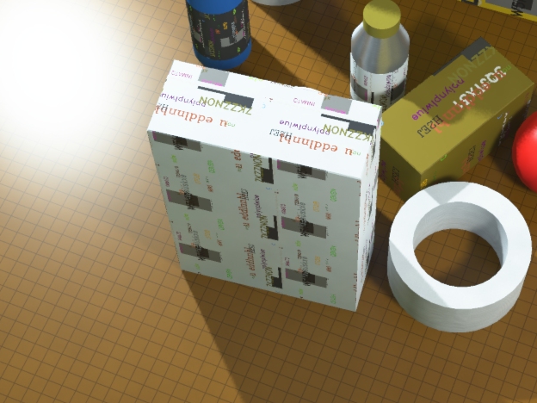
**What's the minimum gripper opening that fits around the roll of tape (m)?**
0.11 m

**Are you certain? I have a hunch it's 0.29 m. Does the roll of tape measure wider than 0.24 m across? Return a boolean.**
False

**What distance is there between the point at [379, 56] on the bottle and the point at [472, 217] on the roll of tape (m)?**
0.15 m

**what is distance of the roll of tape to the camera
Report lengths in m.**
1.07 m

